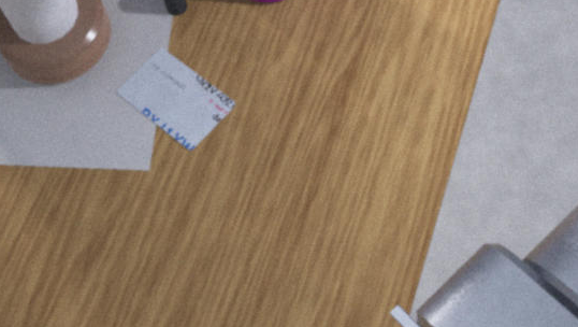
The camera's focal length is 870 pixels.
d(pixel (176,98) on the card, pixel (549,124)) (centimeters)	110
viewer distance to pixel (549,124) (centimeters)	165
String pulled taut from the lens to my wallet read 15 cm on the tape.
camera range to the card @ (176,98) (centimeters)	70
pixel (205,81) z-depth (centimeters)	71
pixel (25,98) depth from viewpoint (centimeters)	71
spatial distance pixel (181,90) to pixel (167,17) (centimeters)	7
